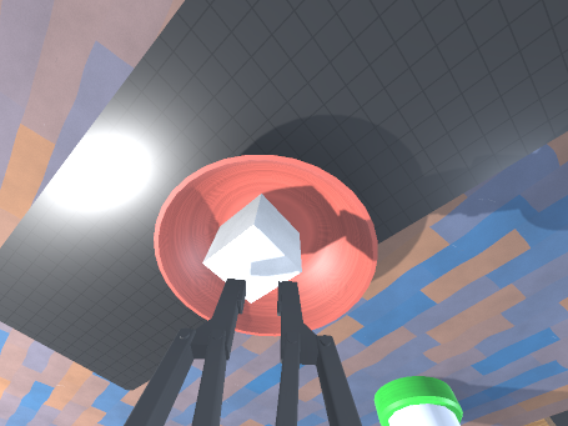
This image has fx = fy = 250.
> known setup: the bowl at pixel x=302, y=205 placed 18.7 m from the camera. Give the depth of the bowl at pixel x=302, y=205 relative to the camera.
Roughly 18.7 centimeters. The 18.7 m figure must have the wrong number or unit.
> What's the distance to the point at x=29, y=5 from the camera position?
13.5 centimeters
